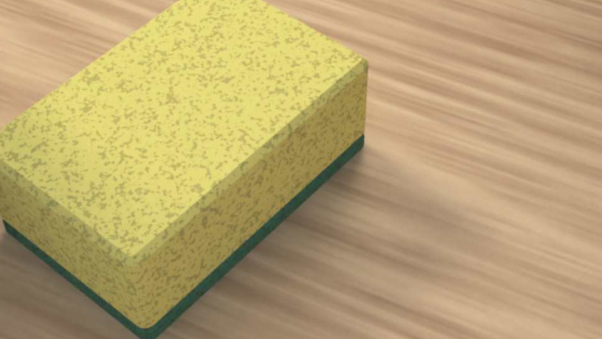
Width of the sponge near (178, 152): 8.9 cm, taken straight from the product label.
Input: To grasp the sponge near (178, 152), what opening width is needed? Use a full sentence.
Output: Edge to edge, the sponge near (178, 152) spans 8.9 cm.
